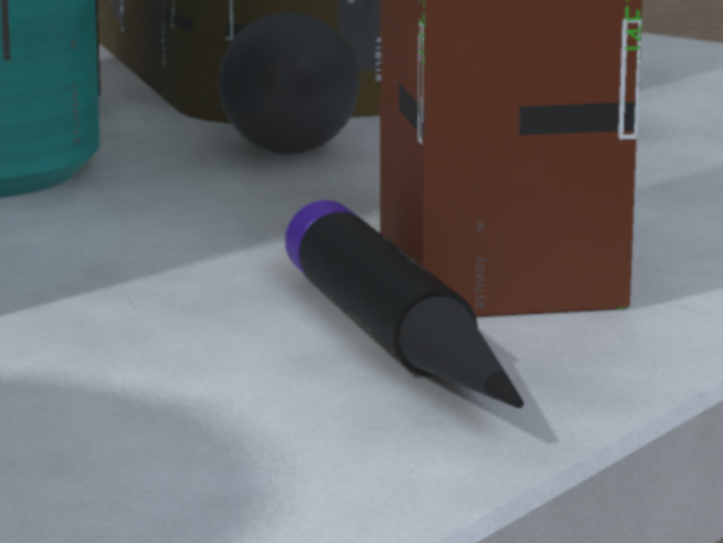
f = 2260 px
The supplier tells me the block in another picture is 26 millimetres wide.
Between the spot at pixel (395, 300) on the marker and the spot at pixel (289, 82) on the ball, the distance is 144 millimetres.
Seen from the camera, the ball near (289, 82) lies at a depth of 518 millimetres.
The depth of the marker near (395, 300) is 384 millimetres.
